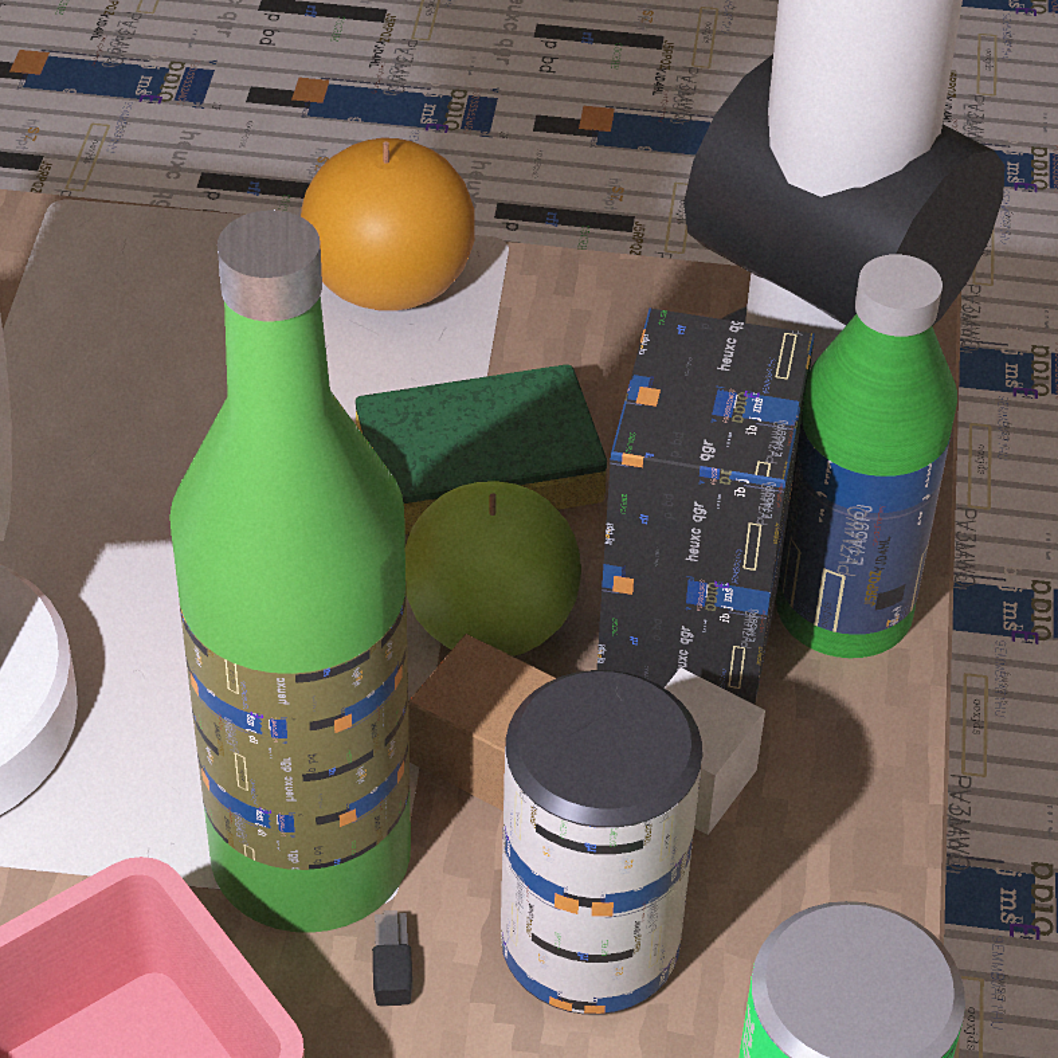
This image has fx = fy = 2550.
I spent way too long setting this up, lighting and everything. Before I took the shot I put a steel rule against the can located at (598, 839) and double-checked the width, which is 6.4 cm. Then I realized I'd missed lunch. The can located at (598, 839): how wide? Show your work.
True size ≈ 6.4 cm (your figure)
So the width is 6.4 cm.
